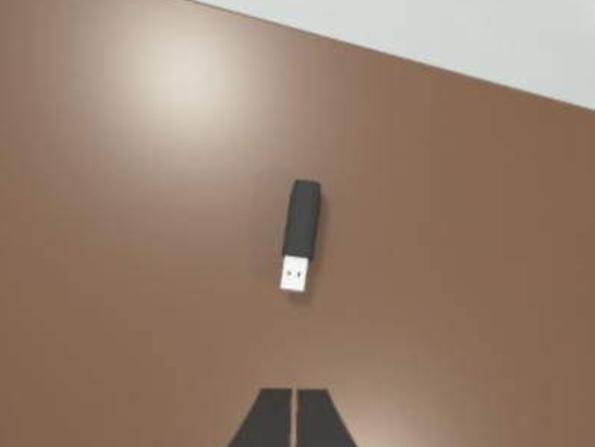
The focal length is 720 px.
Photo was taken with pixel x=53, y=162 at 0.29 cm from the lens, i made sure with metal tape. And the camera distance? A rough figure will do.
Roughly 0.29m. The 0.29 cm figure must have the wrong number or unit.
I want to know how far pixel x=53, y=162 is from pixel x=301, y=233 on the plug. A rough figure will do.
0.11m or so.
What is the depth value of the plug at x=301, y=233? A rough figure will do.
The depth is 0.26m.
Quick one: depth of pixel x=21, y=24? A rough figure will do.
Estimated at 0.3m.
